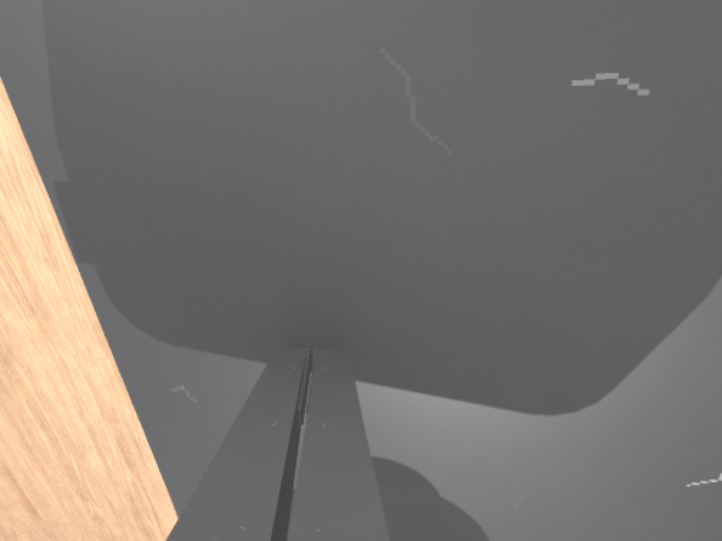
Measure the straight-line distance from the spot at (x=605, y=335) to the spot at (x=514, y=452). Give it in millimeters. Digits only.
32
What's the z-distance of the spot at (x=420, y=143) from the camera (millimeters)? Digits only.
74
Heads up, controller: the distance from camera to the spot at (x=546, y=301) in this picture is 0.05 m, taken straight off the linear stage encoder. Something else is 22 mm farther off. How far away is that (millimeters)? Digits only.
72
